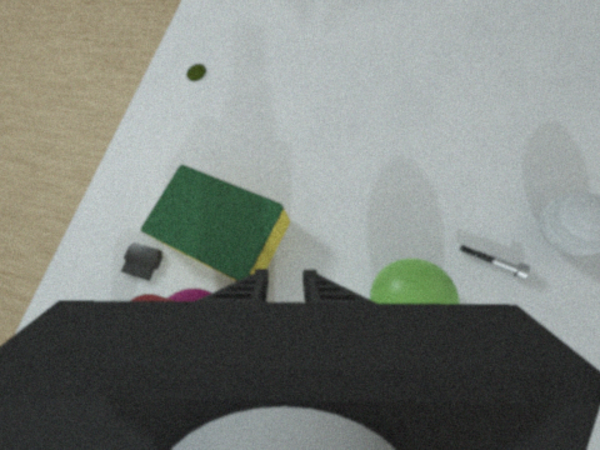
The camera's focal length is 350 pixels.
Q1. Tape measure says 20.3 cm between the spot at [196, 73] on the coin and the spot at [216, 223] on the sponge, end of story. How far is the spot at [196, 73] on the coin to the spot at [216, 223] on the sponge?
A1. 20.3 cm

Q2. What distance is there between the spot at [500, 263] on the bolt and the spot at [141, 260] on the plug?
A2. 28.8 cm

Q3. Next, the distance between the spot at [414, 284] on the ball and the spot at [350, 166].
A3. 13.3 cm

